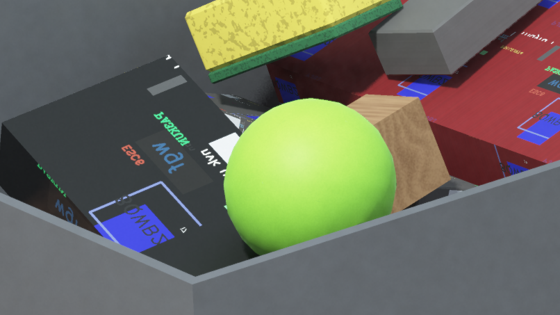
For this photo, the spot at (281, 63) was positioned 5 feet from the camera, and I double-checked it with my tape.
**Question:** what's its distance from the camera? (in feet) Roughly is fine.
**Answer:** 5

